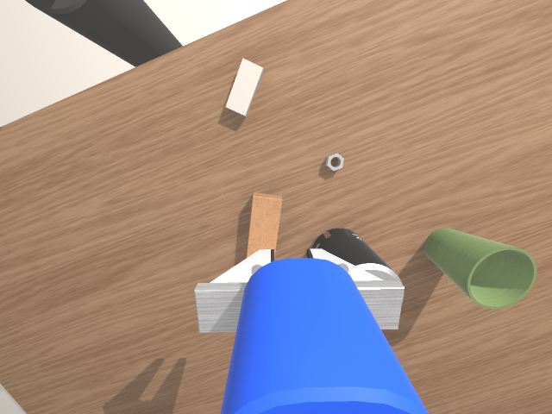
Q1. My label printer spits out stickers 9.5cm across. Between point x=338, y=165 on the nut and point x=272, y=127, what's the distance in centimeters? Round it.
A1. 9cm

